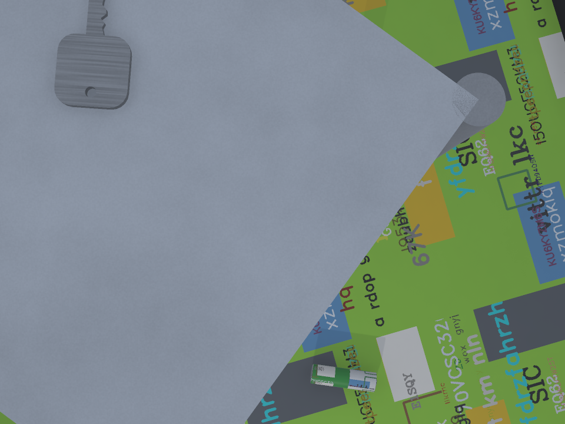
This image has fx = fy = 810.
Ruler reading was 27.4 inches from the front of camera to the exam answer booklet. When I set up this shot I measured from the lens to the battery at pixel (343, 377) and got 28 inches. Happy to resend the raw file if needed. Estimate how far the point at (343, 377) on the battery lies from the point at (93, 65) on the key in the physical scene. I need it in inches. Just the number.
20.5
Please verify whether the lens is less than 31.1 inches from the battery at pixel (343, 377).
Yes.
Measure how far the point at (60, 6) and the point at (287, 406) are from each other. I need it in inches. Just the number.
21.4
